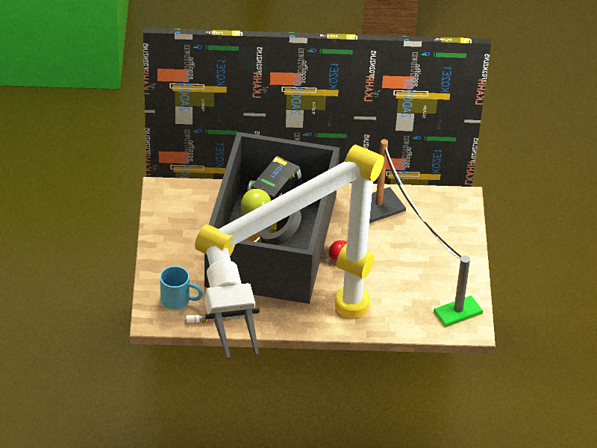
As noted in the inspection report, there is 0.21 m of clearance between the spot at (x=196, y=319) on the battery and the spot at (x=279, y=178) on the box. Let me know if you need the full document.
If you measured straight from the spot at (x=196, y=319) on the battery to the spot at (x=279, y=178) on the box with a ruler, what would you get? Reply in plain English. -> Taking depth into account, the spot at (x=196, y=319) on the battery and the spot at (x=279, y=178) on the box are 0.21 m apart.
